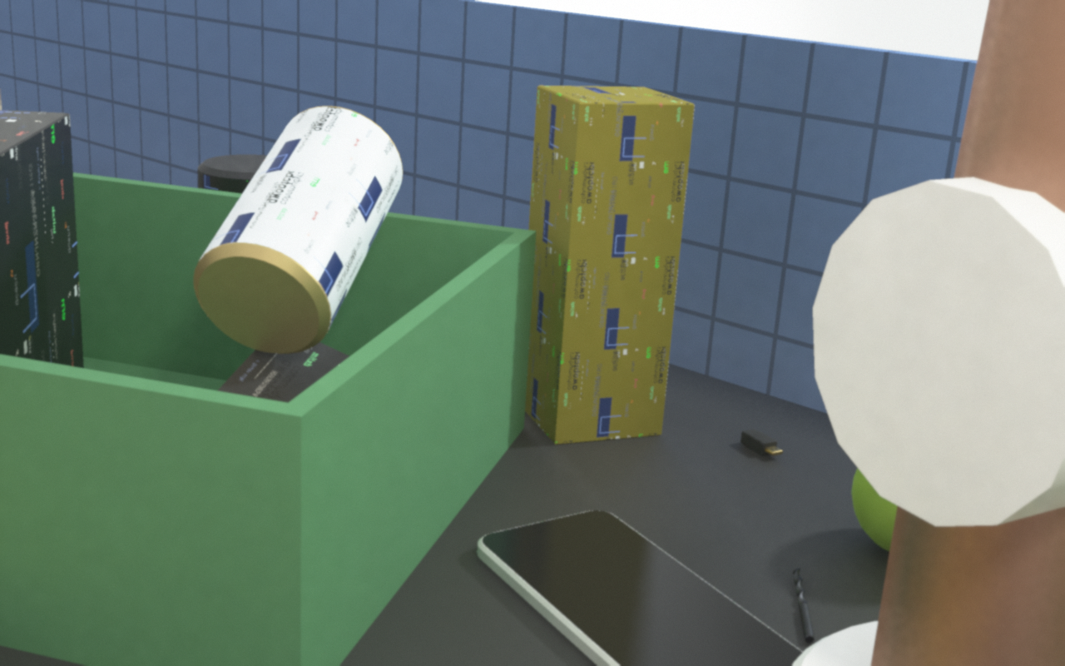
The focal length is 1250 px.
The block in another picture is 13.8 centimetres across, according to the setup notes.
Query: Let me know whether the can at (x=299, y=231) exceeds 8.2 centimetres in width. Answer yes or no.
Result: no
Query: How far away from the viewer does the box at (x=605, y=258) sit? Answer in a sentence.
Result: The scene depth at the box at (x=605, y=258) is 69.3 centimetres.
